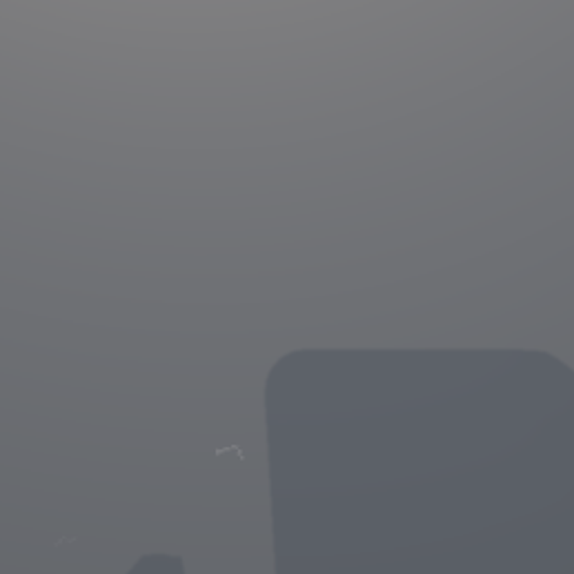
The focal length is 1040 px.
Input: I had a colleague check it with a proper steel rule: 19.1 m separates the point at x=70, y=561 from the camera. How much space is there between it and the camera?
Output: 19.1 m can't be right. It looks like about 19.1 centimetres.
